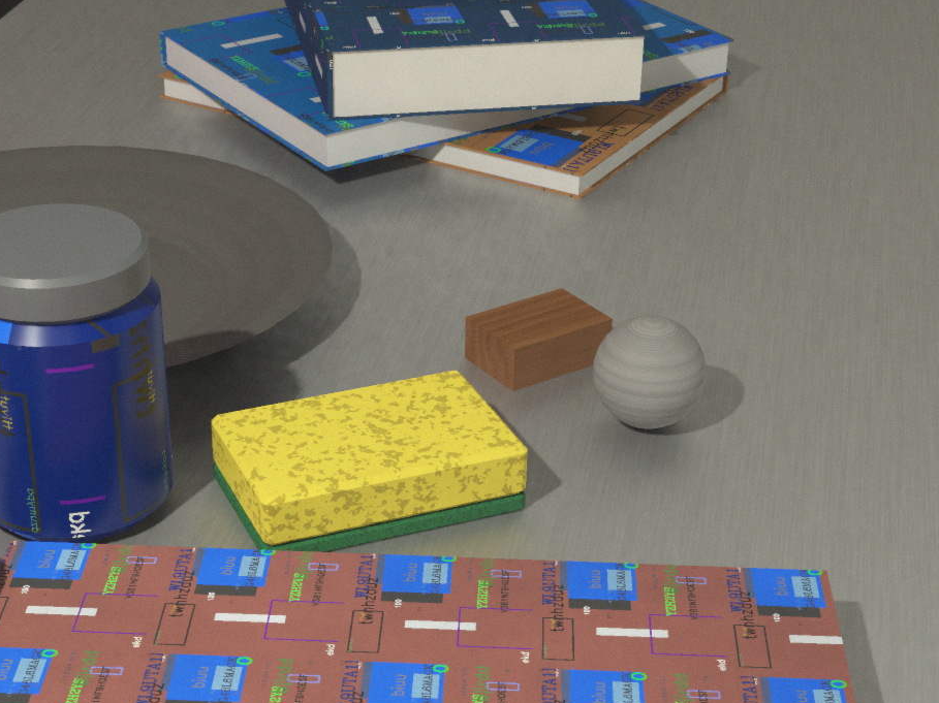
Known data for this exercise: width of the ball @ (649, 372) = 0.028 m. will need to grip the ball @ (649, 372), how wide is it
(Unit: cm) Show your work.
Physical span ≈ 2.8 cm (your figure)
No estimate is needed, so the answer is 2.8 cm.
